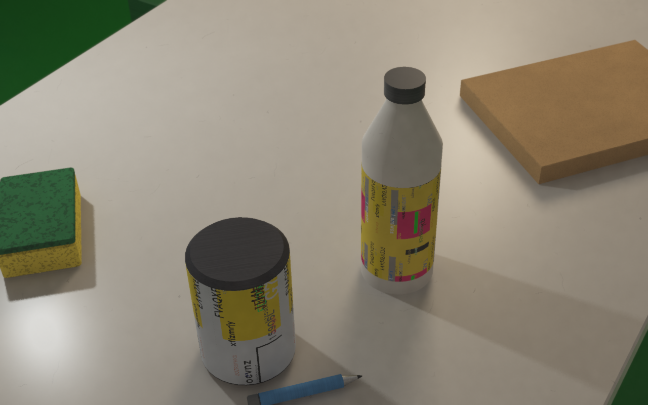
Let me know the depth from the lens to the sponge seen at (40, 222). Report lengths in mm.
Approximately 778 mm.
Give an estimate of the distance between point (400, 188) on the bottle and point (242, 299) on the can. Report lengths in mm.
Estimated: 149 mm.
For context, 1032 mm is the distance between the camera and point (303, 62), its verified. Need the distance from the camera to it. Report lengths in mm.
Using the given value, 1032 mm.
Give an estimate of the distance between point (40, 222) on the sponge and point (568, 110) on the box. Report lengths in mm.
It comes to 520 mm.
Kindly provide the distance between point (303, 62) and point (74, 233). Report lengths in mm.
374 mm
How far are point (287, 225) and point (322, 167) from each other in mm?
It comes to 90 mm.
